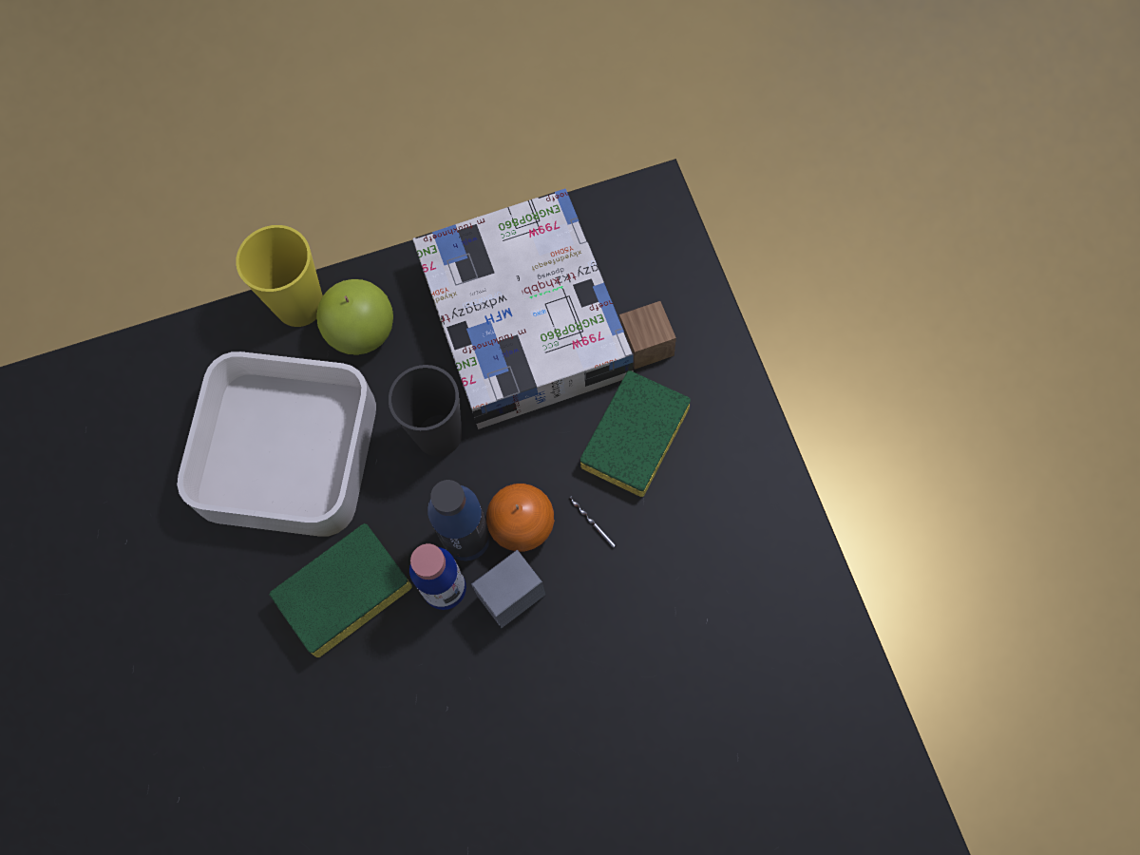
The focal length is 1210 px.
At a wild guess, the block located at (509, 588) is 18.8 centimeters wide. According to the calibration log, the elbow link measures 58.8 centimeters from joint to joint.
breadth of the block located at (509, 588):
5.6 centimeters
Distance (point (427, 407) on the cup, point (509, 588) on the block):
21.8 centimeters
